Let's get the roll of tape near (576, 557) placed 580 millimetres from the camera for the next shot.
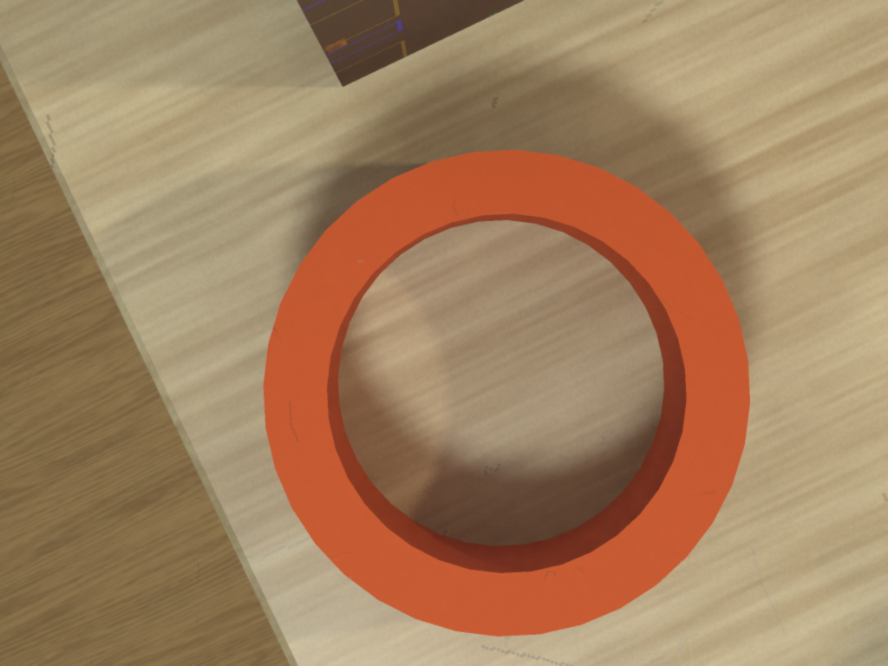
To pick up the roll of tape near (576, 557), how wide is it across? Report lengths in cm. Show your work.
Distance ≈ 46.5 cm
Edges: (313, 248), (700, 538)
Apparent size = sqrt((700 - 313)^2 + (538 - 248)^2) = 484 px
Focal length ≈ 2200 px
Actual size = distance * apparent size / focal length = 46.5 * 484 / 2200 = 10.2 cm
